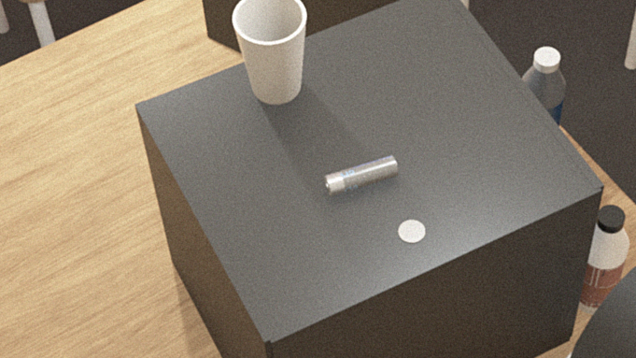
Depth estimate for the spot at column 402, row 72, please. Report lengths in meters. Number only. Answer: 1.42
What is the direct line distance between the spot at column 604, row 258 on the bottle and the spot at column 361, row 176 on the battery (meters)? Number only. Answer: 0.33
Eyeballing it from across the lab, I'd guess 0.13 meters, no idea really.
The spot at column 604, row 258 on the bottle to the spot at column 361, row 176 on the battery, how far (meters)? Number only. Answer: 0.33
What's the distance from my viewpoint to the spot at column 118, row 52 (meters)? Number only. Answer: 1.86
